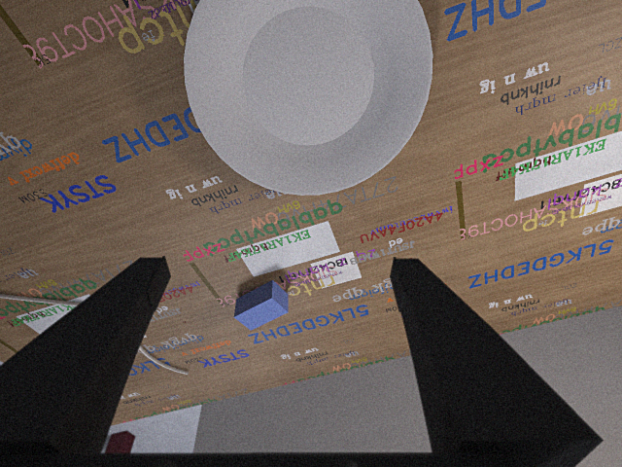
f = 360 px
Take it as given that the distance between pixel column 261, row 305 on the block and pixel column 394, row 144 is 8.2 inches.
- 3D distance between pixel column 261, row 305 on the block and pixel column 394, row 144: 8.2 inches
